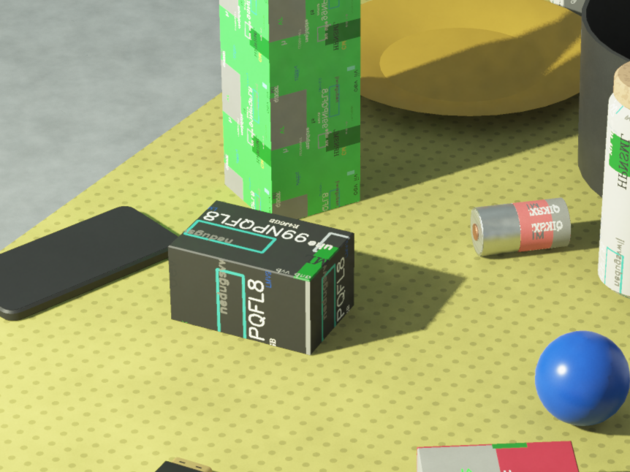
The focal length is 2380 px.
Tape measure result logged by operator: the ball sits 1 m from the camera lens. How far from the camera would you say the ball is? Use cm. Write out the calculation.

Distance from the camera = 100.0 cm (as stated)
Answer: 100.0 cm
